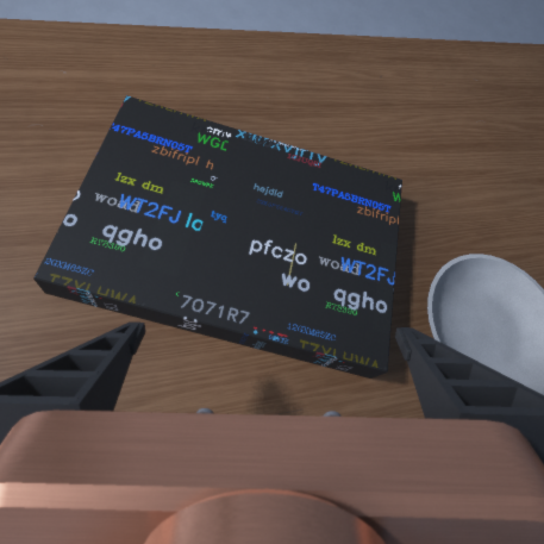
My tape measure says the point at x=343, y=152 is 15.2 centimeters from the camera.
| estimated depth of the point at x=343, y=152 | 15.2 centimeters |
